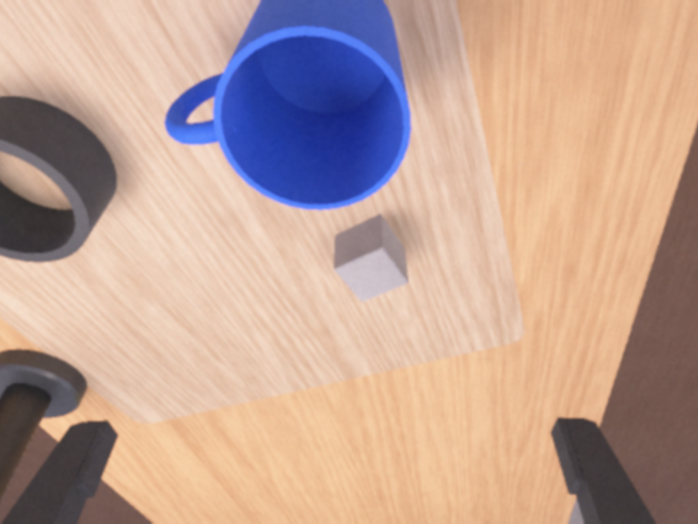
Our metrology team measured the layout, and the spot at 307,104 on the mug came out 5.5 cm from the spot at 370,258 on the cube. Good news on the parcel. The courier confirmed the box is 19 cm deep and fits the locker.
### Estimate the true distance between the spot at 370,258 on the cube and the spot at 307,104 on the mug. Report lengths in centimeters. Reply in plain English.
The distance from the spot at 370,258 on the cube to the spot at 307,104 on the mug is 5.5 cm.

